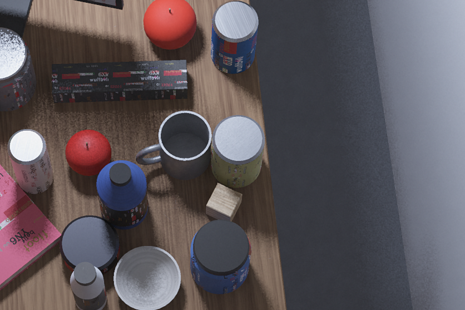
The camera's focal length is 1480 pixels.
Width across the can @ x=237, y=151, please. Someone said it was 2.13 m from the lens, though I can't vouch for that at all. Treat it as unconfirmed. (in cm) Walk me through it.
Distance ≈ 206.7 cm
Endpoints: (211, 150), (262, 152)
Size in the image = √((262 − 211)² + (152 − 150)²) = 51 px
True size = distance × size in the image ÷ focal length = 206.7 × 51 ÷ 1480 = 7.1 cm
